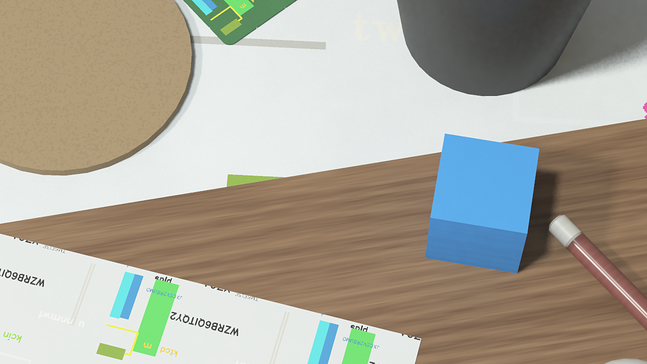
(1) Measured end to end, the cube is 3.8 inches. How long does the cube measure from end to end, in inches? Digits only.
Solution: 3.8
